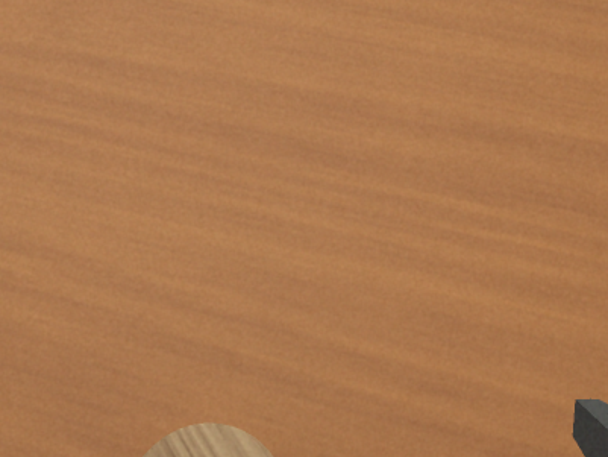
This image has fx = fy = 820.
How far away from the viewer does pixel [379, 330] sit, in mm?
180 millimeters.
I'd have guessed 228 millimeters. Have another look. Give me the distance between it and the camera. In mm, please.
180 millimeters.
